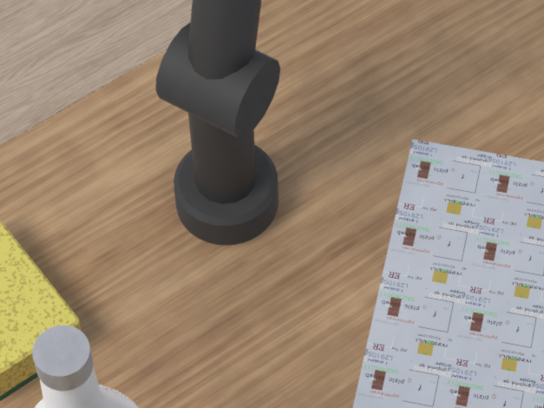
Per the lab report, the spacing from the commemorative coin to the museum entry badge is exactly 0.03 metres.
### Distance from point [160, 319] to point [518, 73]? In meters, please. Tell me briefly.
The segment joining point [518, 73] and point [160, 319] has a length of 0.34 metres.

